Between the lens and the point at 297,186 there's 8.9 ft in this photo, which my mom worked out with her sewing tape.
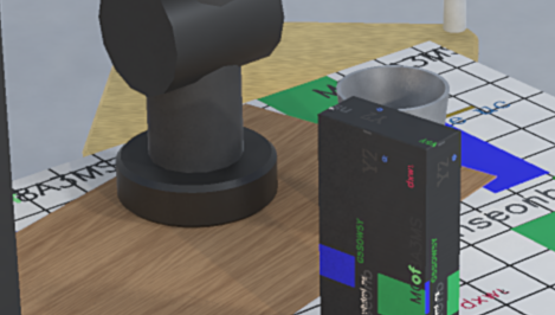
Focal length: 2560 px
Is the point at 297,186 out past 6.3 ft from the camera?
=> Yep
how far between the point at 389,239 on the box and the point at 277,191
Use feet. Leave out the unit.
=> 1.4
